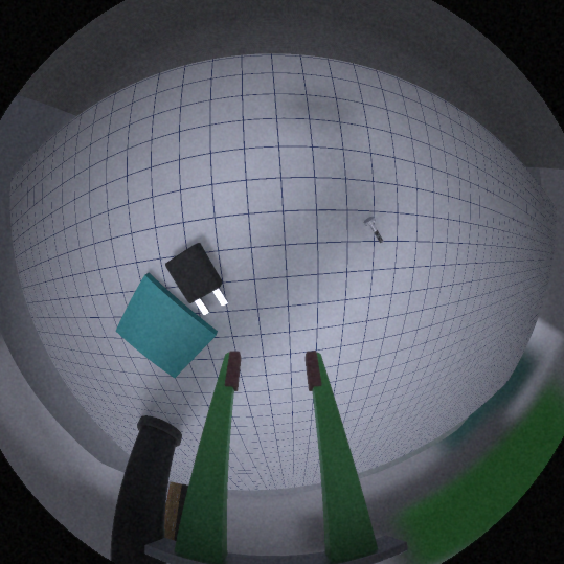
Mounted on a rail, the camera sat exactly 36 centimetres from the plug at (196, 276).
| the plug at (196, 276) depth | 36 centimetres |
